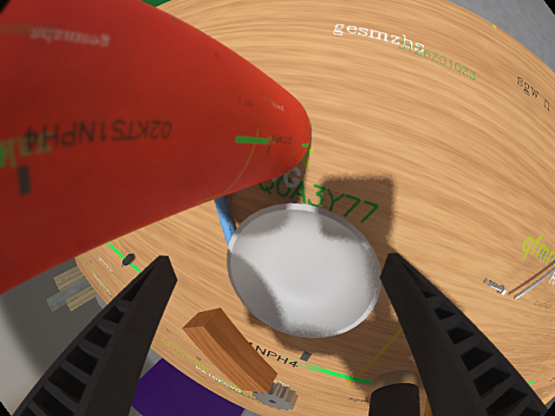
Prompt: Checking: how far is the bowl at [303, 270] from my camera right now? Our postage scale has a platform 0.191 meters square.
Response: 0.129 meters

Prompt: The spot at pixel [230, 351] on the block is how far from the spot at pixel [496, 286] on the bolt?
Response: 0.221 meters

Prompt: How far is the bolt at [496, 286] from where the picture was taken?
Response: 0.08 meters

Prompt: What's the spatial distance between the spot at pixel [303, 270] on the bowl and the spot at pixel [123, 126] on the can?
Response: 0.126 meters

